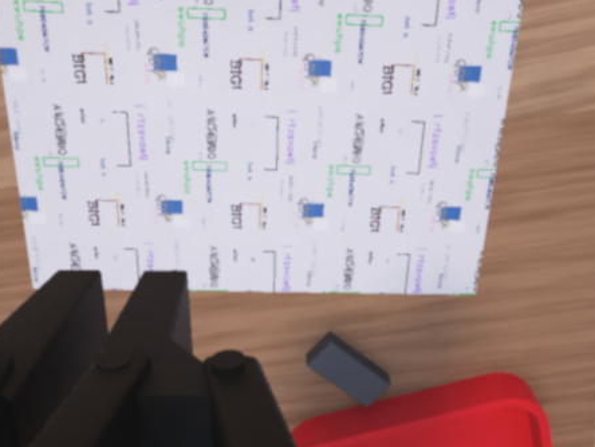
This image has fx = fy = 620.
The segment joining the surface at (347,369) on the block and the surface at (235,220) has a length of 5.1 inches.
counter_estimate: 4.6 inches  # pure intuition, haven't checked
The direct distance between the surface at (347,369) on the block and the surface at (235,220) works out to 5.1 inches.
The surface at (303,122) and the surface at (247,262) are 4 inches apart.
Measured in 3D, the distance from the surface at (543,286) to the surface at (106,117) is 12.1 inches.
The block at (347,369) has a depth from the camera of 16.8 inches.
